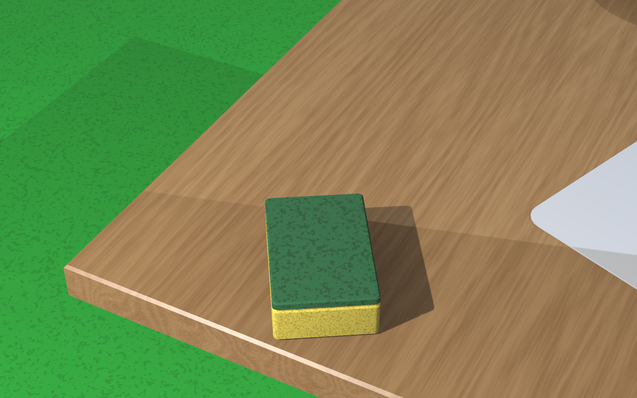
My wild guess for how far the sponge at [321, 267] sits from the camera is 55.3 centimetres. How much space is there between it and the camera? 67 centimetres
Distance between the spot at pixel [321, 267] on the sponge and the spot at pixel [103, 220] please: 142.4 centimetres
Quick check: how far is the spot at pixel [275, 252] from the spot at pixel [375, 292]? 7 centimetres
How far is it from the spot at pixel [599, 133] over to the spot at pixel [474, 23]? 18 centimetres
